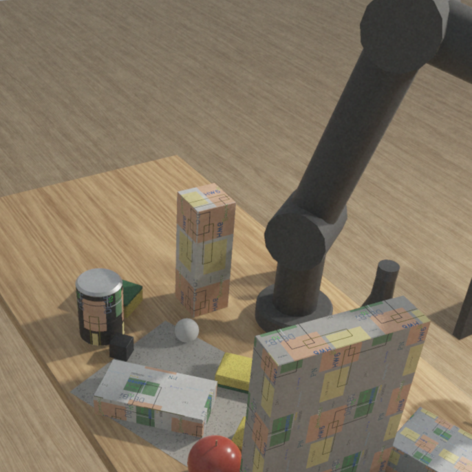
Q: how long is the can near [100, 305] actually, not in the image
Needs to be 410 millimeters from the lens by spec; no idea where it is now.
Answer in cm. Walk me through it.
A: Distance from the camera ≈ 121.0 cm
Edge pixels: (97, 268), (103, 346)
Size in the image = √((103 - 97)² + (346 - 268)²) = 78 px
Focal length ≈ 750 px
Real size = distance from the camera × size in the image / focal length = 121.0 × 78 / 750 = 12.6 cm
